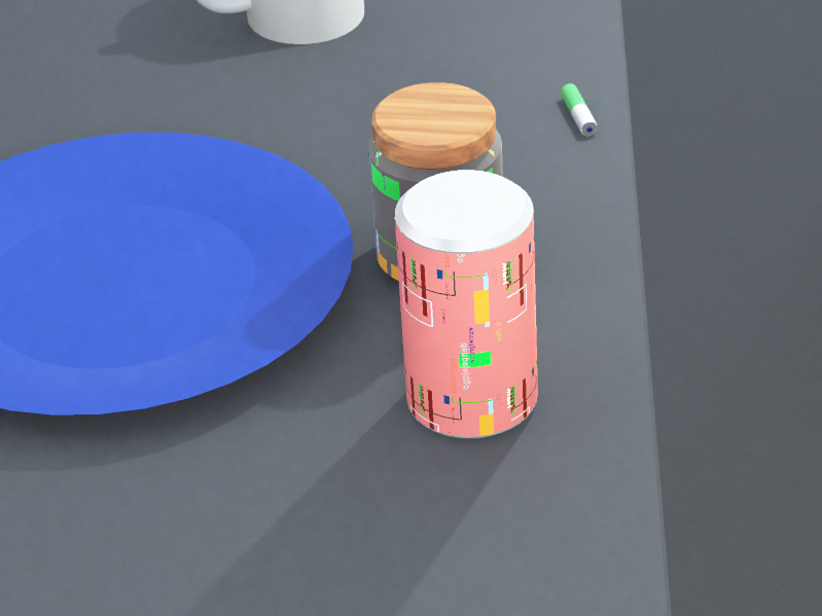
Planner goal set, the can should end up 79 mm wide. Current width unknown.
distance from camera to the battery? About 1381 mm.
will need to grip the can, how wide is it About 65 mm.
